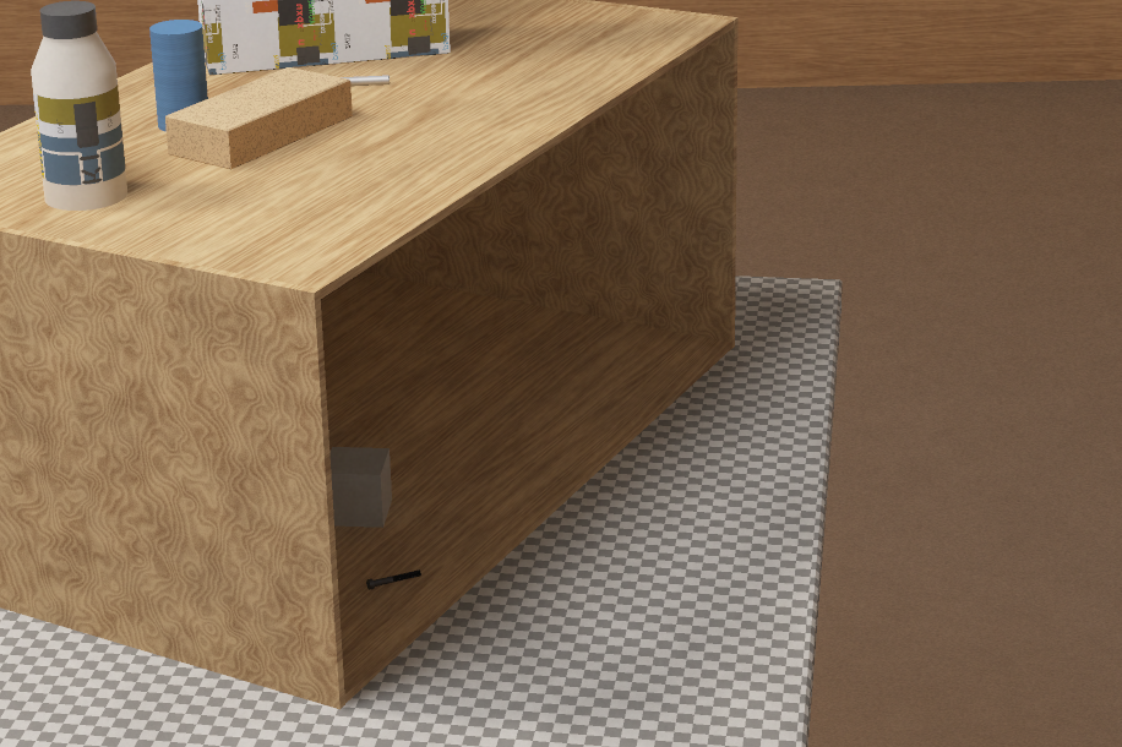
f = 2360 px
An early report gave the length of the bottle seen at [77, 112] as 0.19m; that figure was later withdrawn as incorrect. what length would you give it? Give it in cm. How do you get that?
Distance ≈ 128.9 cm
Endpoints: (66, 1), (87, 209)
Apparent span = √((87 − 66)² + (209 − 1)²) = 209 px
Actual span = distance × apparent span ÷ focal length = 128.9 × 209 ÷ 2360 = 11.4 cm
